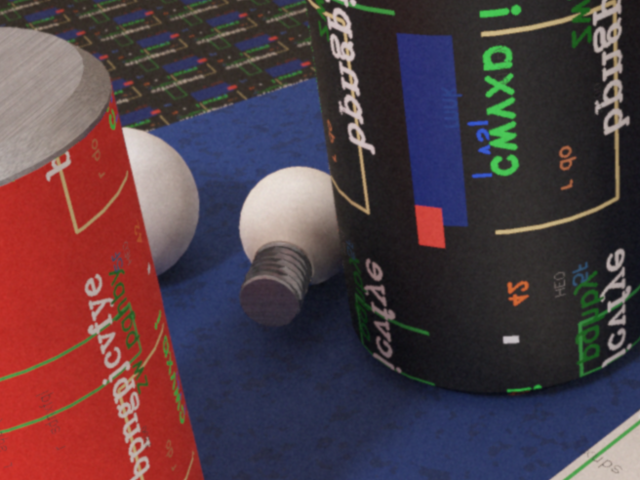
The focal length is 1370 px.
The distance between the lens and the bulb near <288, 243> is 37 cm.
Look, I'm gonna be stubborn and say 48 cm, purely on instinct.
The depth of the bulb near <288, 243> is 37 cm.
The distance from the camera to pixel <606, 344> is 33.5 cm.
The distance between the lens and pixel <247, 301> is 36.2 cm.
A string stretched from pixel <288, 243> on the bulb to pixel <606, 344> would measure 9 cm.
